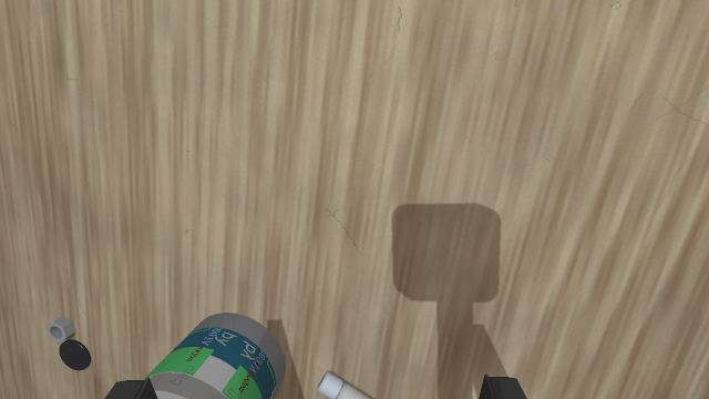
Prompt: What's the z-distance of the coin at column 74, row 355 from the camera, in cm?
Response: 25.9cm.

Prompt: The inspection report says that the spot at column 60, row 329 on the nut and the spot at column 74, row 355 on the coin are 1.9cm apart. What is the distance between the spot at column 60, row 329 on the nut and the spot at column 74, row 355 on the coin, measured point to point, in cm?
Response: 1.9cm.

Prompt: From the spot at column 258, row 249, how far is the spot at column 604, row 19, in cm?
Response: 18.8cm.

